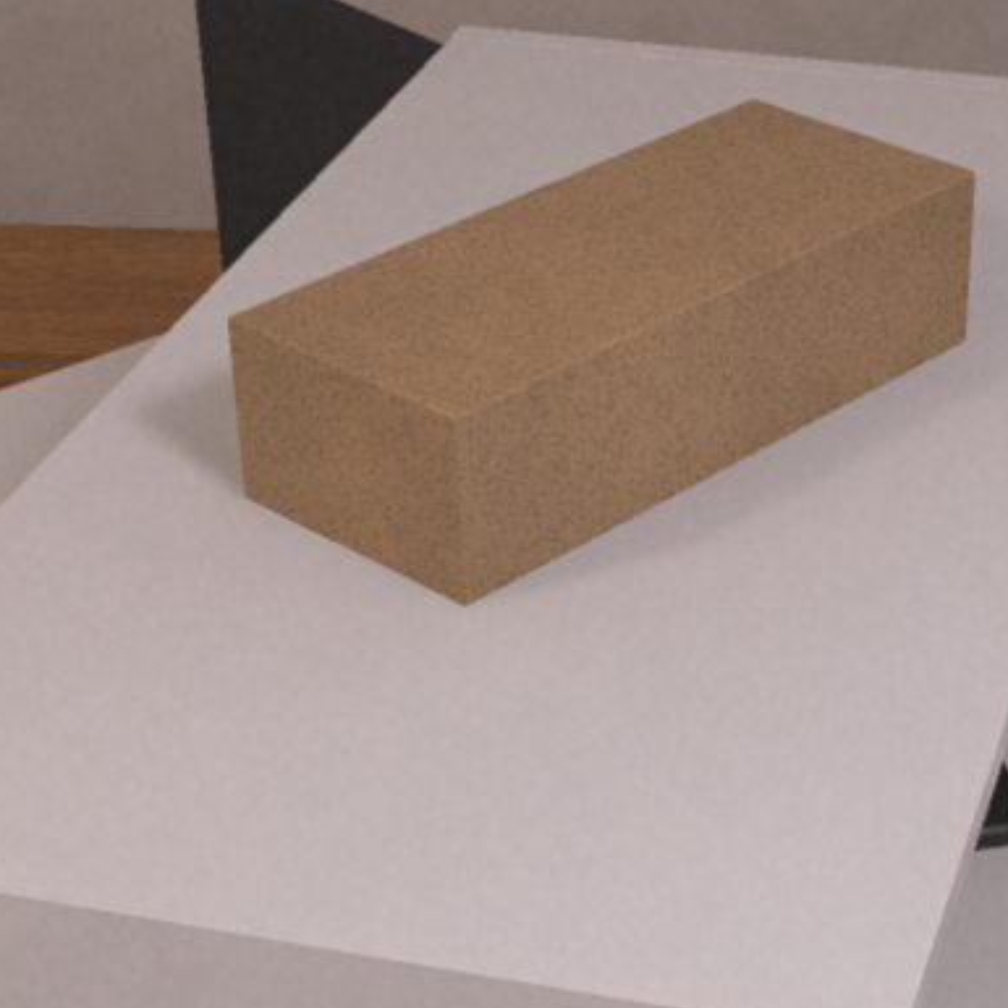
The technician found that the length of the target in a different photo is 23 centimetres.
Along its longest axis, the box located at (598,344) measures 20.2 centimetres.
